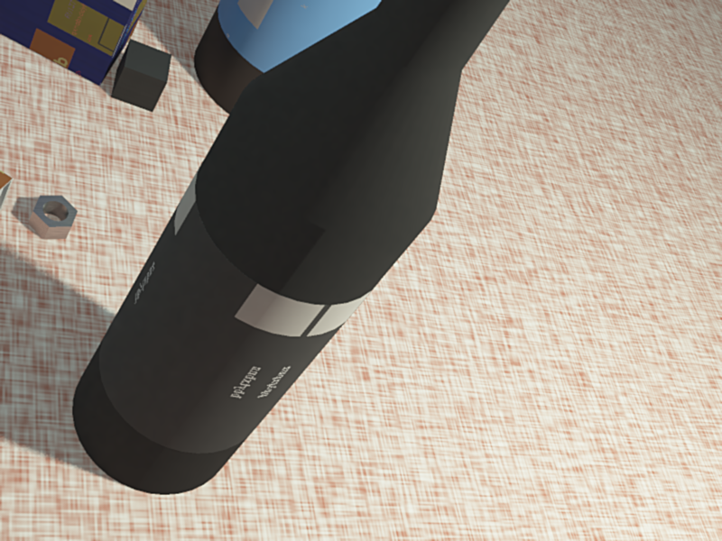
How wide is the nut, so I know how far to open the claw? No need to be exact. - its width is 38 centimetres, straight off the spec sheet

Roughly 2 centimetres. The 38 centimetres figure must have the wrong number or unit.

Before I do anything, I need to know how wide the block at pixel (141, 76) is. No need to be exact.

around 3 centimetres

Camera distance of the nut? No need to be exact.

around 51 centimetres

